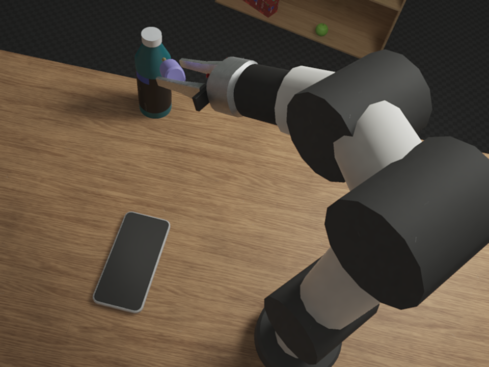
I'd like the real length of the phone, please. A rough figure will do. It's 6 inches long.
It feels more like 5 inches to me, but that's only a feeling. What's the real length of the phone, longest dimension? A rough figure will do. My estimate is 6 inches.
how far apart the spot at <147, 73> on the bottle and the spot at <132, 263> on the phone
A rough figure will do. About 12 inches apart.
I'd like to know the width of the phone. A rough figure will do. Maybe 3 inches.
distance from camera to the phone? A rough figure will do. Looks like 29 inches.
